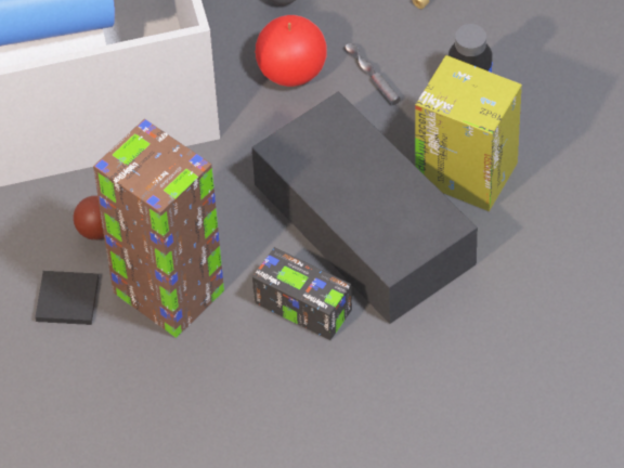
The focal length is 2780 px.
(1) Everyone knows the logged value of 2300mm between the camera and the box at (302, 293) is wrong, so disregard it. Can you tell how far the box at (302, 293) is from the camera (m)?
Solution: 2.58 m
